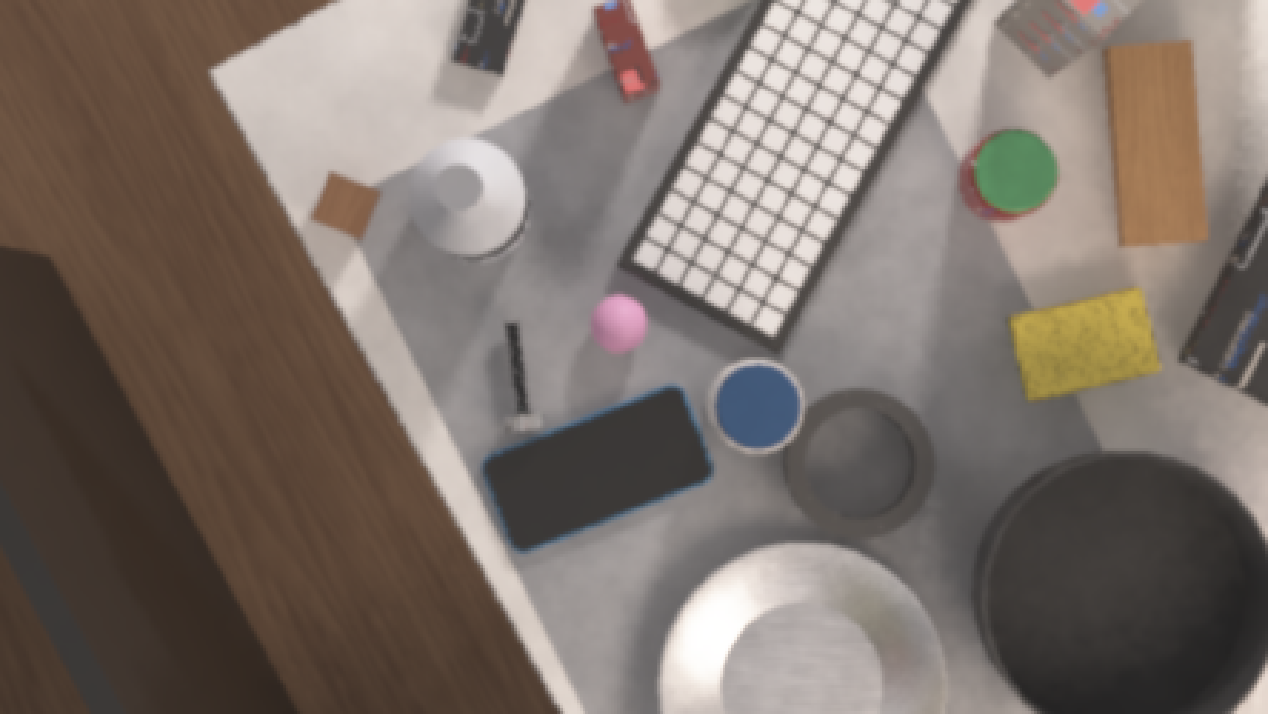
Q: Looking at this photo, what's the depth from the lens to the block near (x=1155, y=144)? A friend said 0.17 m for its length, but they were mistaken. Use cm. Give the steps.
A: Physical size ≈ 14.1 cm
Edge pixels: (1147, 43), (1163, 245)
Size in the image = √((1163 - 1147)² + (245 - 43)²) = 203 px
Focal length ≈ 3830 px
Distance from the camera = focal length × physical size / size in the image = 3830 × 14.1 / 203 = 266.0 cm
